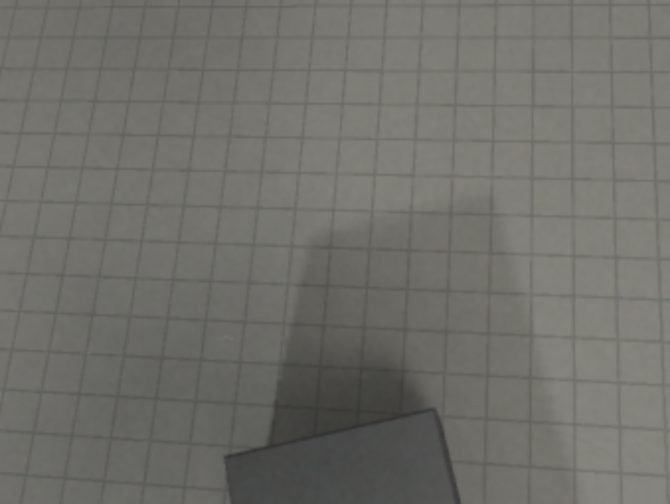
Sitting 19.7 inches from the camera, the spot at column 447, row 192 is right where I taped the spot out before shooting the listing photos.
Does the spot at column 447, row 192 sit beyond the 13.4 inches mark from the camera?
Yes.
